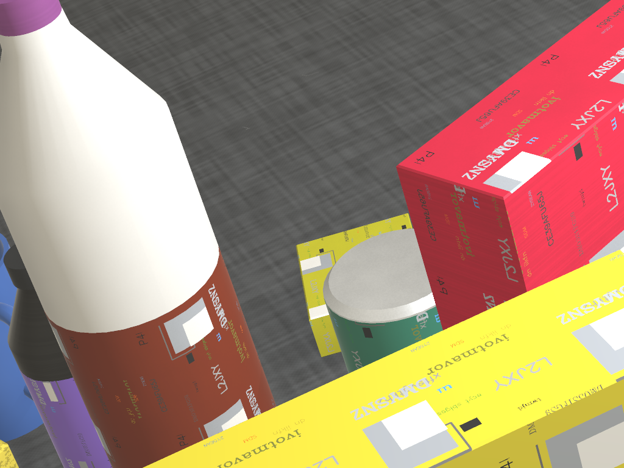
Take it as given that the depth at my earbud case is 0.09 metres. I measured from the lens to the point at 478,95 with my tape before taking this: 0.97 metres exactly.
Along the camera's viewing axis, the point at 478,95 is 0.97 metres out.
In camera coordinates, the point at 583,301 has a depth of 0.43 metres.
